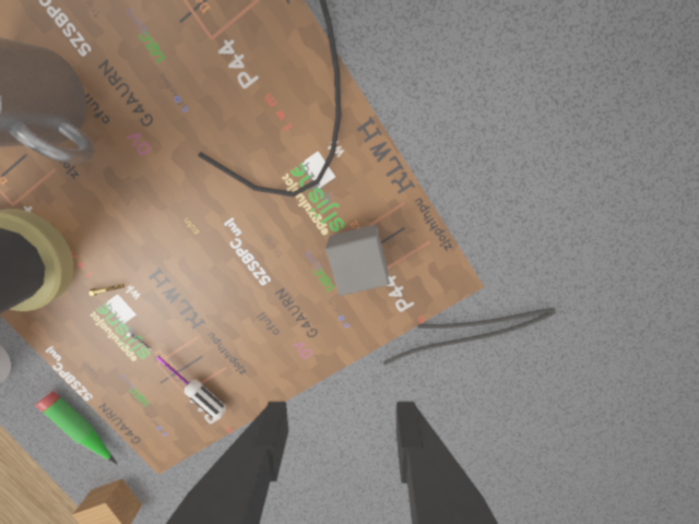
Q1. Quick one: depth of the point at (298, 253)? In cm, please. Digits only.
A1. 37.5

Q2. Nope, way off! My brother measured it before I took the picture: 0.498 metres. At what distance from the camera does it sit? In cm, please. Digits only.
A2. 49.8

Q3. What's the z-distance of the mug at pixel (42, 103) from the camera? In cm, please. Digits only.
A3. 39.3

